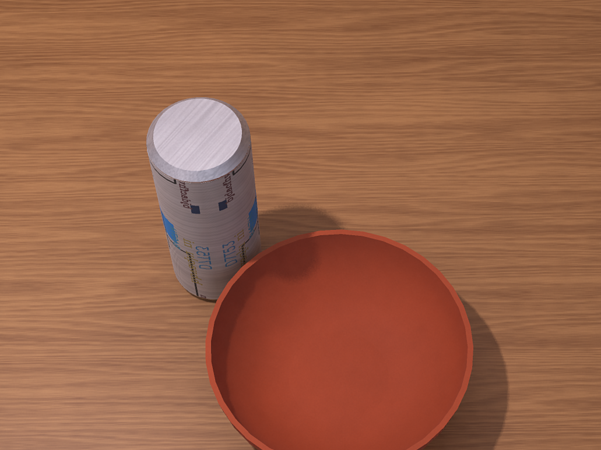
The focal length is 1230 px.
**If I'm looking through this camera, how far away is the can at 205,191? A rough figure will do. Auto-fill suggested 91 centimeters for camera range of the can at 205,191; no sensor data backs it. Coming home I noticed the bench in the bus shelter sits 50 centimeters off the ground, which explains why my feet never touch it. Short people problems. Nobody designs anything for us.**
62 centimeters

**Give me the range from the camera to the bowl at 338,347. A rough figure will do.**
70 centimeters

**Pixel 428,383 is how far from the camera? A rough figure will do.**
68 centimeters

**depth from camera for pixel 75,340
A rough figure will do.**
71 centimeters

